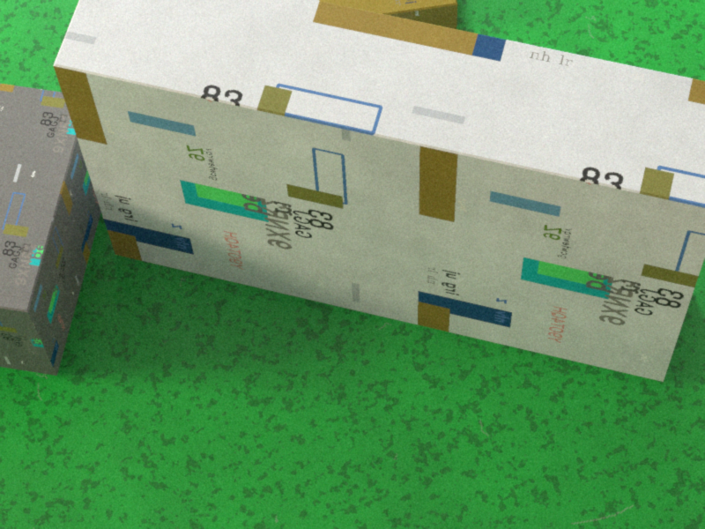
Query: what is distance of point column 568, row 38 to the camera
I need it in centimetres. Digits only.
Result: 100.3
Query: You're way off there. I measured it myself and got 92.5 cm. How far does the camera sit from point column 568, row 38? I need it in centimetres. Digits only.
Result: 92.5
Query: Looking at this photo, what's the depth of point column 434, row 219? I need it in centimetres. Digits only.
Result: 75.6
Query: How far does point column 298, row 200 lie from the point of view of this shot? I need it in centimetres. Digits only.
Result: 77.3
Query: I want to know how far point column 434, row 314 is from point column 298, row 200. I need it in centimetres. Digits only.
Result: 10.4
